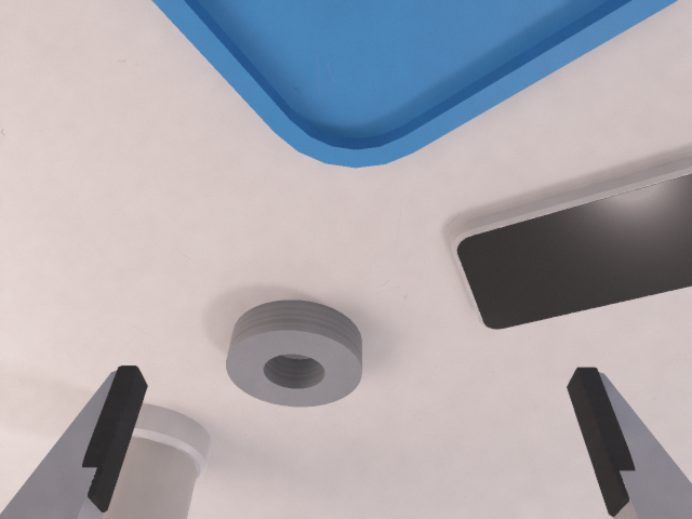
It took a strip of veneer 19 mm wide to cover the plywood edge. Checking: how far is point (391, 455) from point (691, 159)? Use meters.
about 0.273 m

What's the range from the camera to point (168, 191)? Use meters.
about 0.213 m

